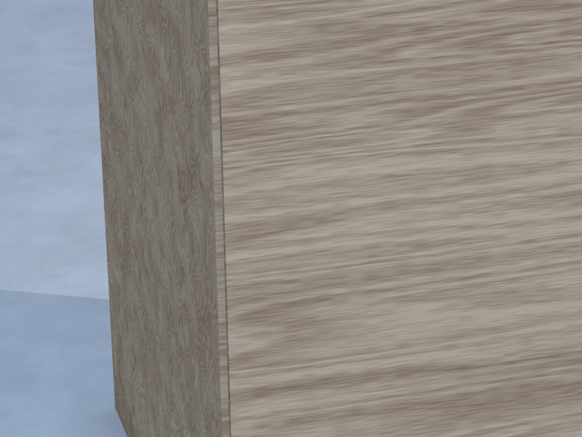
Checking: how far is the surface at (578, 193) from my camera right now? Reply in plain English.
104.8 cm.

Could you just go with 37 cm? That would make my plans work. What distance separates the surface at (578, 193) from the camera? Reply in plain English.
The depth is 104.8 cm.

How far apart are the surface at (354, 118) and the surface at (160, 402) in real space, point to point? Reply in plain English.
I'd say 27.4 cm.

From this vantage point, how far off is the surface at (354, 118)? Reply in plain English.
About 100 cm from the camera.

